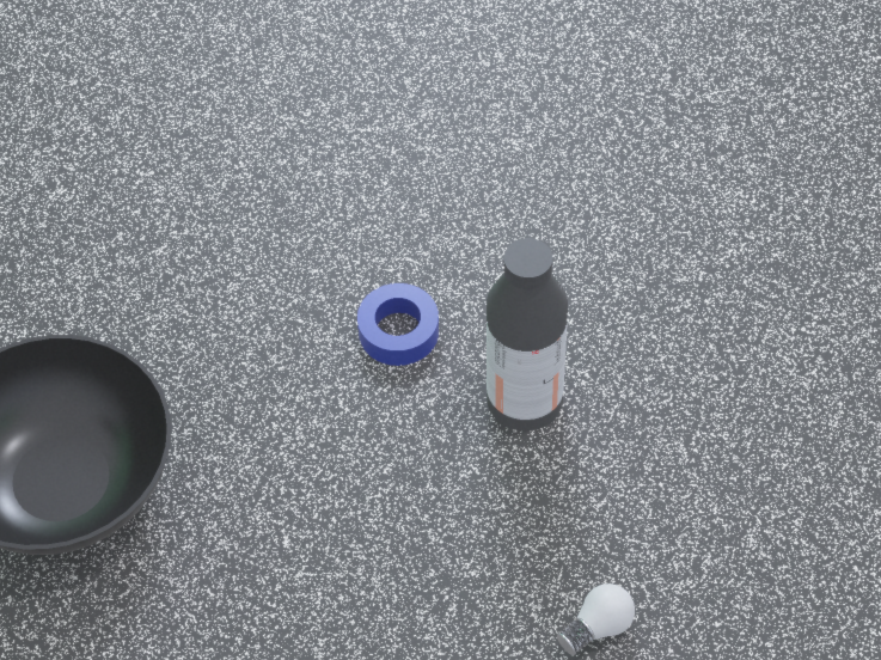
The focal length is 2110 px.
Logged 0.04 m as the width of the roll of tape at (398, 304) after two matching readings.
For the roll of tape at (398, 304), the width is 0.04 m.
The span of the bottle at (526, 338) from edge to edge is 0.04 m.
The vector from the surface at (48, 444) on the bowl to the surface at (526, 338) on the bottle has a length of 0.25 m.
